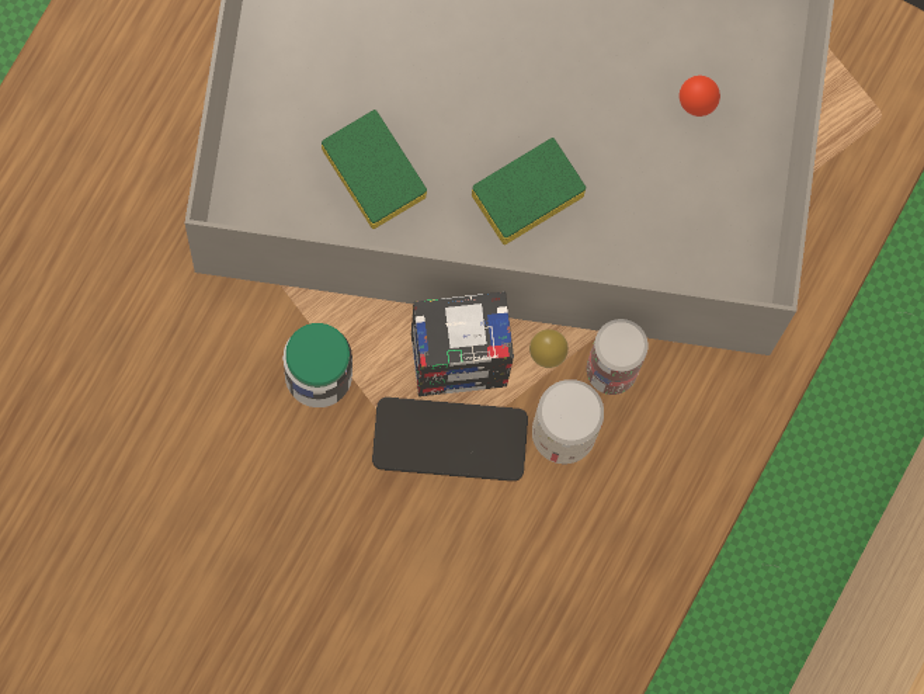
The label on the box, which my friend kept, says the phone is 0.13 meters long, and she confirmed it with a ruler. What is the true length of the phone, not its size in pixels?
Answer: 0.13 meters.
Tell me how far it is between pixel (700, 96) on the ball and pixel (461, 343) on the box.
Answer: Roughly 0.34 meters.
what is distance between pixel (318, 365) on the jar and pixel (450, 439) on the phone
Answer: Roughly 0.15 meters.
